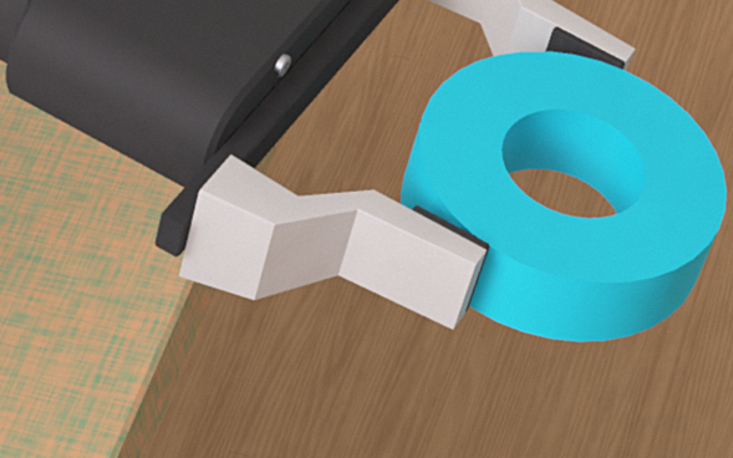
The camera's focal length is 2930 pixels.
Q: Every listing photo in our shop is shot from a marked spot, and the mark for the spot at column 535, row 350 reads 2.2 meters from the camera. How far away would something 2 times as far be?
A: 4.4 meters
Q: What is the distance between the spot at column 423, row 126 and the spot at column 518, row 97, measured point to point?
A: around 0.025 meters
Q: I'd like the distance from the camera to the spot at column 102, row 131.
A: around 0.632 meters
